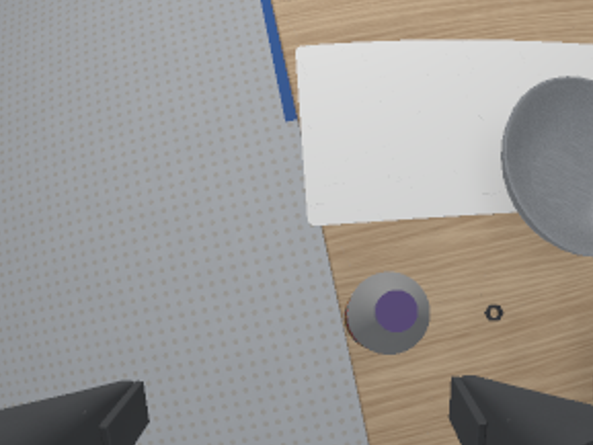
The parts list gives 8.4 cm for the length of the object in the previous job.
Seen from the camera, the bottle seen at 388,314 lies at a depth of 36 cm.
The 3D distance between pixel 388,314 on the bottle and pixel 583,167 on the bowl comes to 32.4 cm.
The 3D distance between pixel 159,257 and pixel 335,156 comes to 103.3 cm.
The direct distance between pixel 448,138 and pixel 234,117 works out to 107.7 cm.
